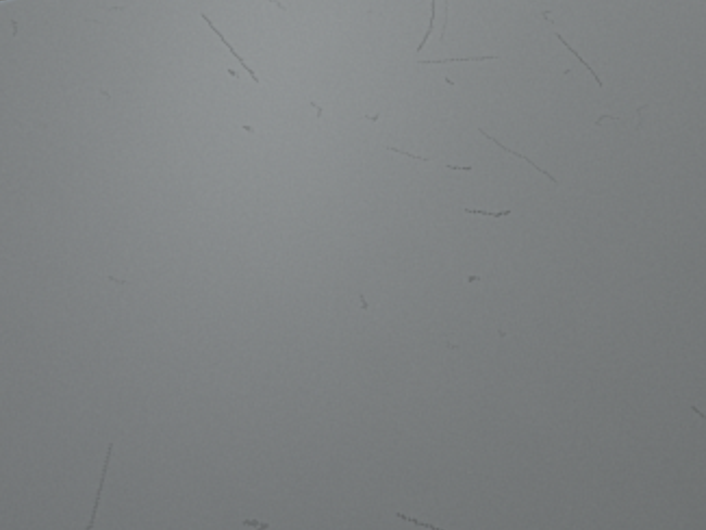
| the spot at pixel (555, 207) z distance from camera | 29 cm. |
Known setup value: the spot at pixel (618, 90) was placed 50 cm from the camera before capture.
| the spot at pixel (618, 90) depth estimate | 50 cm. |
